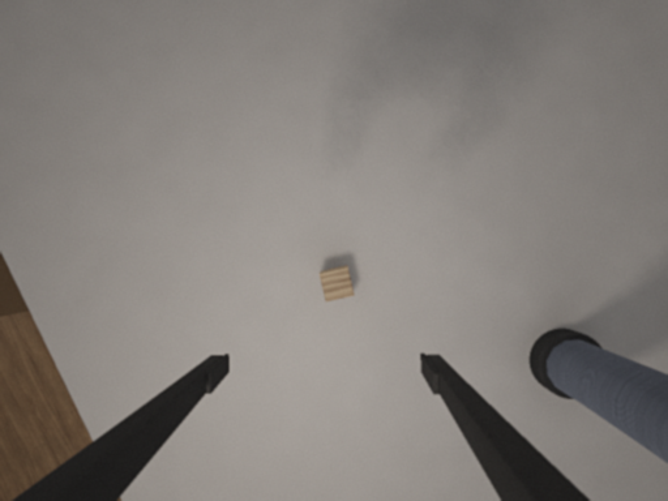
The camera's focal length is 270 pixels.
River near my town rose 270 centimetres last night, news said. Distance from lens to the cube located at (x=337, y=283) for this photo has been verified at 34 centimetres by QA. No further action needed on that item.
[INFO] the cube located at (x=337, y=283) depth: 34 centimetres
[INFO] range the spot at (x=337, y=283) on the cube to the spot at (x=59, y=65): 51 centimetres
